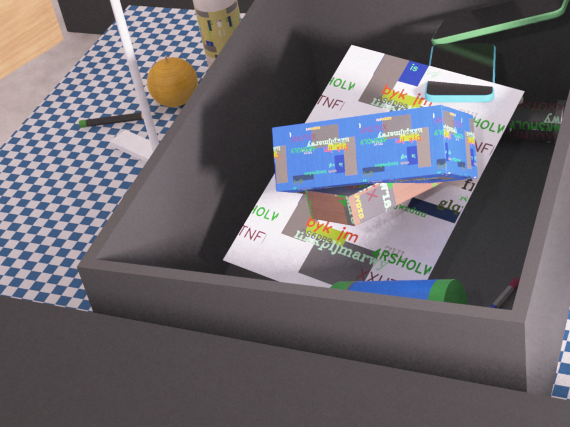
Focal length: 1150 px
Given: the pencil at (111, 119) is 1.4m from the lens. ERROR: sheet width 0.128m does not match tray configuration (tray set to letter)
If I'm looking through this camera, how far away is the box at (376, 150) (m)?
0.918m
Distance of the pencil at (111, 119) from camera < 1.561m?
yes
